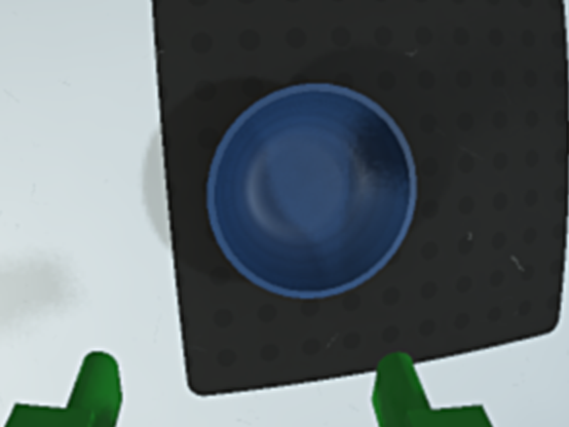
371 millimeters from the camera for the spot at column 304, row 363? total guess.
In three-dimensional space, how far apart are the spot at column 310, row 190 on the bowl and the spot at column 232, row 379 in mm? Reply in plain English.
Taking depth into account, the spot at column 310, row 190 on the bowl and the spot at column 232, row 379 are 104 millimeters apart.
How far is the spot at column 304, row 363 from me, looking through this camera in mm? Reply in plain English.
In camera coordinates, the spot at column 304, row 363 has a depth of 284 millimeters.
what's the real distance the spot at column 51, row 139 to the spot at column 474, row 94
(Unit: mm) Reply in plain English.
In the real scene, the spot at column 51, row 139 and the spot at column 474, row 94 are separated by 209 millimeters, point to point.
